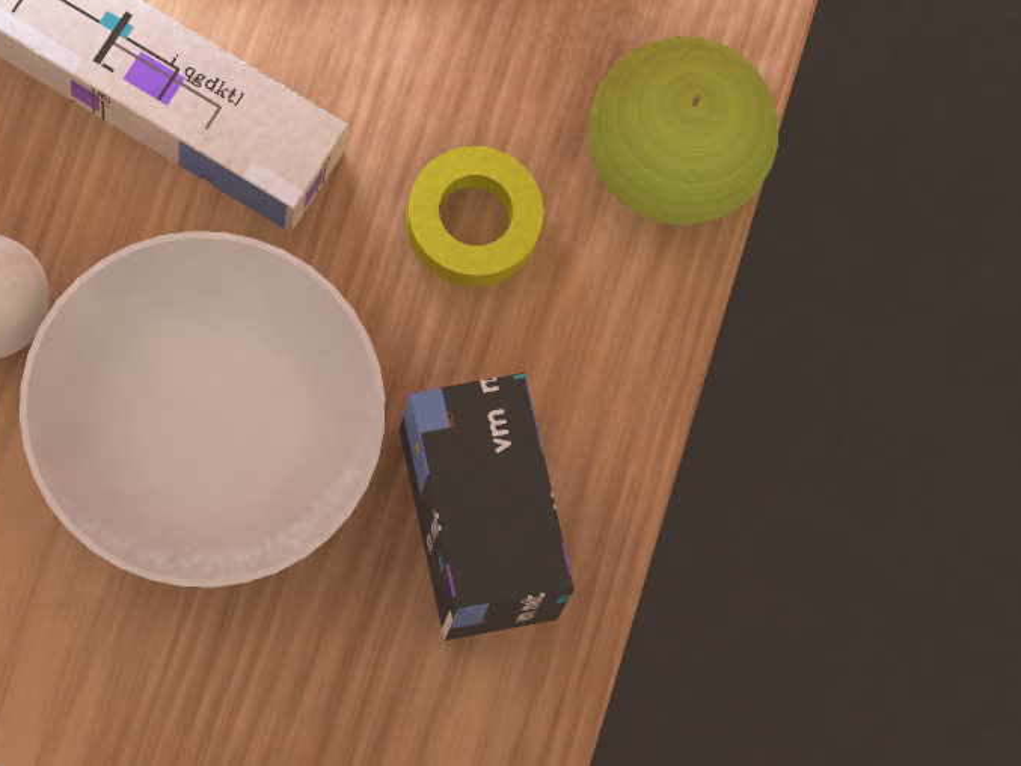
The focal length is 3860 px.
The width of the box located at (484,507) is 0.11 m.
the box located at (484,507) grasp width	0.11 m
